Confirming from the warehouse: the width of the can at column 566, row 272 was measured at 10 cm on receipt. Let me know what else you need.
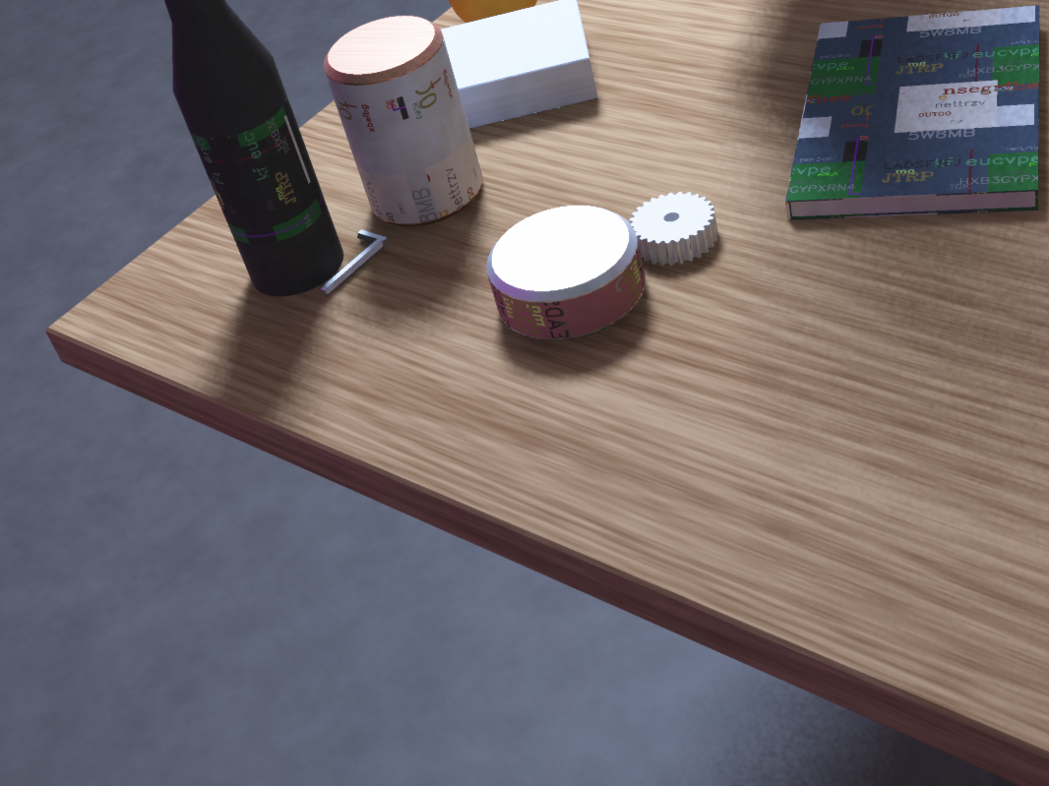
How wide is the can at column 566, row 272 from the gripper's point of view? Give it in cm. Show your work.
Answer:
True size ≈ 10.0 cm (given)
There's nothing to calculate: the width is 10.0 cm.
